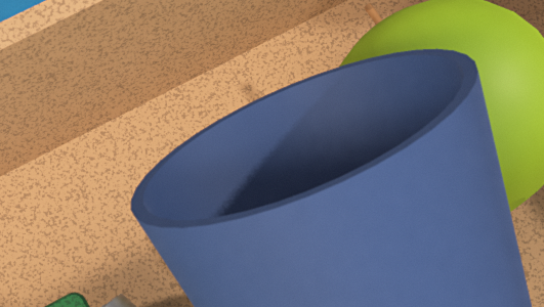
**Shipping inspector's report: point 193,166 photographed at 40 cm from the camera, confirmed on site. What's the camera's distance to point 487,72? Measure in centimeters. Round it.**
Depth: 45 cm.

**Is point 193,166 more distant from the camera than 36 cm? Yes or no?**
Yes.

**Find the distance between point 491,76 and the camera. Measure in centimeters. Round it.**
The depth is 45 cm.

